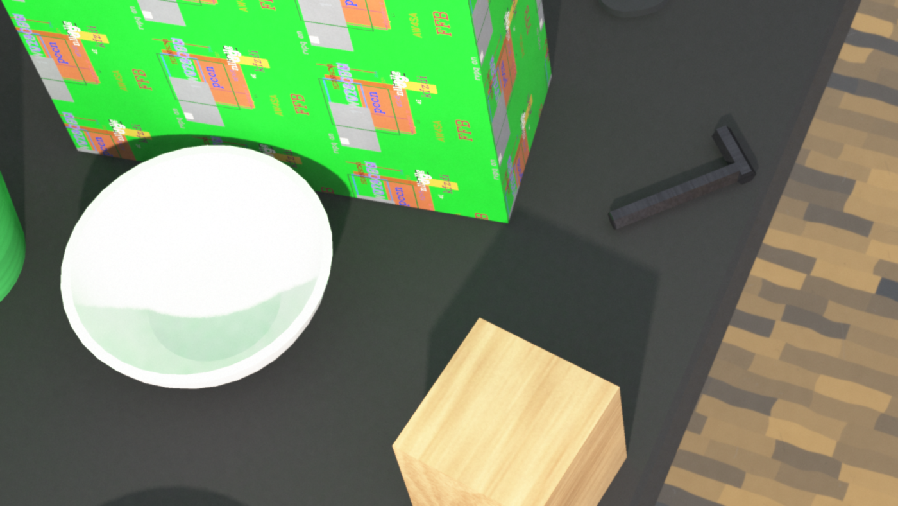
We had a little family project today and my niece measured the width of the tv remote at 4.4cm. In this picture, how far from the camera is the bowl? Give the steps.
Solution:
Real span: about 8.5 cm
Opposite edges: (61, 267), (330, 267)
Apparent span = 330 - 61 = 269 px
Focal length: about 1970 px
Depth = focal length * real span / apparent span = 1970 * 8.5 / 269 = 62.2 cm
